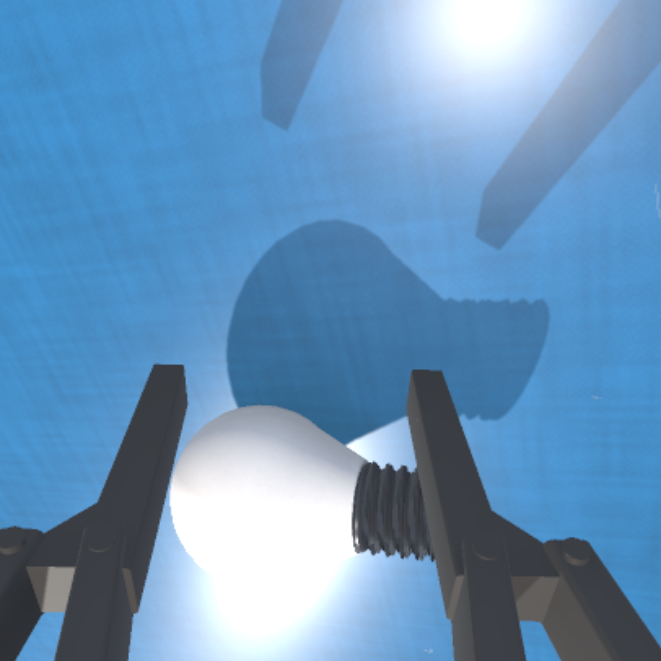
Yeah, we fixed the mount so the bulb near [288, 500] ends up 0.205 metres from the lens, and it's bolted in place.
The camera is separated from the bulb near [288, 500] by 0.205 metres.
